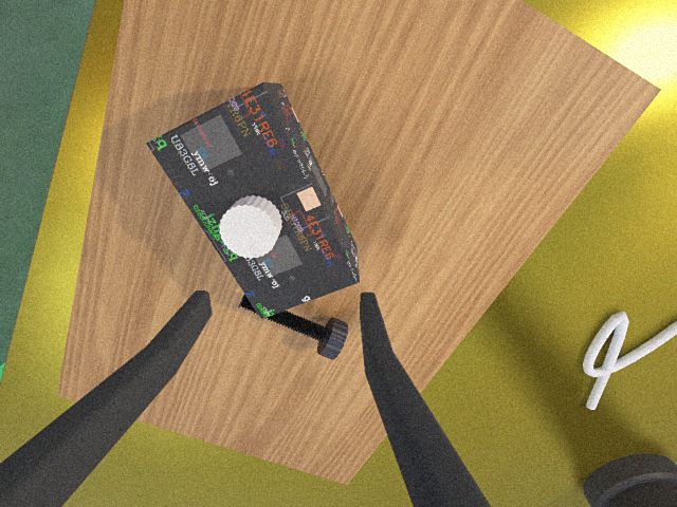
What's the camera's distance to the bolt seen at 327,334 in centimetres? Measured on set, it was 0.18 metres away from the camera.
18 cm

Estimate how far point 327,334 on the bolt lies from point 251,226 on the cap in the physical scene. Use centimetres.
8.4 cm

